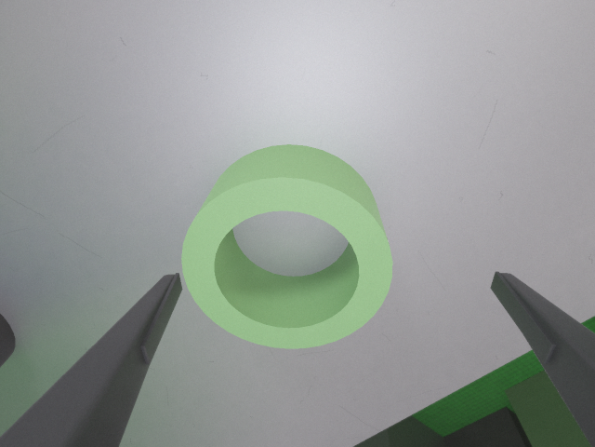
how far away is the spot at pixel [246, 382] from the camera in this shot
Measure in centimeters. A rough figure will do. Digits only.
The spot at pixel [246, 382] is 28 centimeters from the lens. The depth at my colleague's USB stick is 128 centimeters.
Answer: 28
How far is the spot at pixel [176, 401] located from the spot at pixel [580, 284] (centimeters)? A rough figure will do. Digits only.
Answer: 30
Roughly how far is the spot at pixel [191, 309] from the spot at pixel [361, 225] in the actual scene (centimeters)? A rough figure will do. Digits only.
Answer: 14
